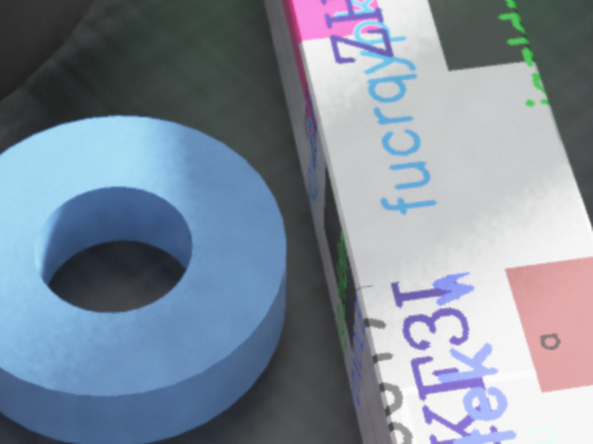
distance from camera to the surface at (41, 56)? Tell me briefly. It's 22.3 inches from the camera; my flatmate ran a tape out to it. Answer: From what you told me, 22.3 inches.
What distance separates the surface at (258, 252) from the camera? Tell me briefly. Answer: 19.6 inches from the camera.
